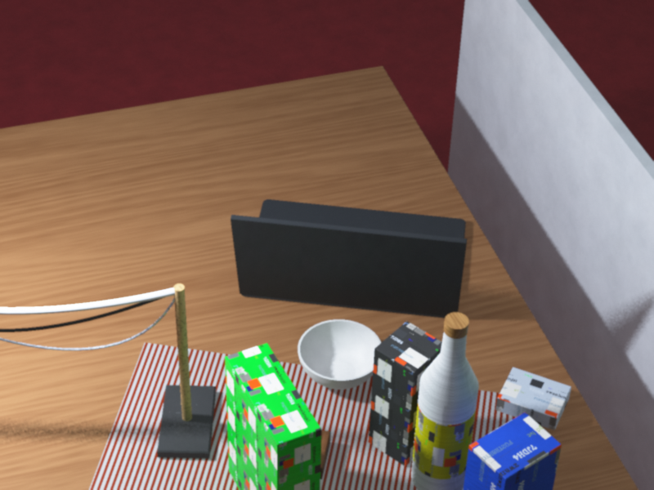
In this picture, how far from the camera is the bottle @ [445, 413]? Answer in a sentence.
The depth of the bottle @ [445, 413] is 1.85m.

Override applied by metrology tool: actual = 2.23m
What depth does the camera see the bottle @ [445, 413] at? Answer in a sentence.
Relative to the camera, the bottle @ [445, 413] sits at a depth of 2.23m.

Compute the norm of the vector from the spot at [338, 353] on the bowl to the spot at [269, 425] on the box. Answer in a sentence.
The spot at [338, 353] on the bowl and the spot at [269, 425] on the box are 0.5m apart.

